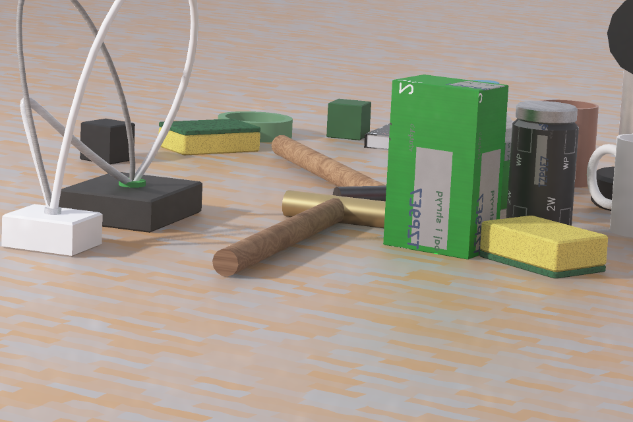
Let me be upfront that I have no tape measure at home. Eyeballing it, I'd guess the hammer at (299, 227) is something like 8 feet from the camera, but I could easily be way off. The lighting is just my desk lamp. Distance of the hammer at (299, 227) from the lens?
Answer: about 7 feet
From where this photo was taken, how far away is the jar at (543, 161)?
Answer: about 7 feet
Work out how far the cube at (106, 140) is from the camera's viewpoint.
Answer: about 8 feet
